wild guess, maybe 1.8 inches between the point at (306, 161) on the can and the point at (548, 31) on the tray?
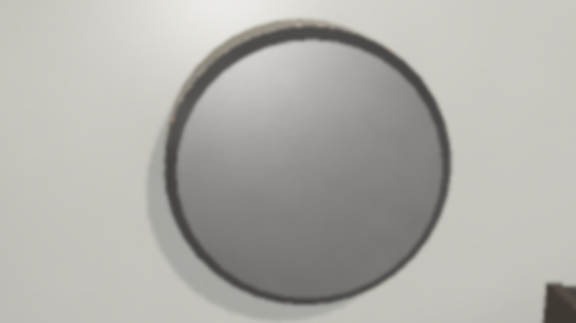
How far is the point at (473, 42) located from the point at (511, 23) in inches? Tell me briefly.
I get 0.5 inches.
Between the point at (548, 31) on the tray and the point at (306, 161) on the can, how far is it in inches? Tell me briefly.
Roughly 3.7 inches.
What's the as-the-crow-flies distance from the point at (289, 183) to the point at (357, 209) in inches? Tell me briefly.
approx 0.8 inches
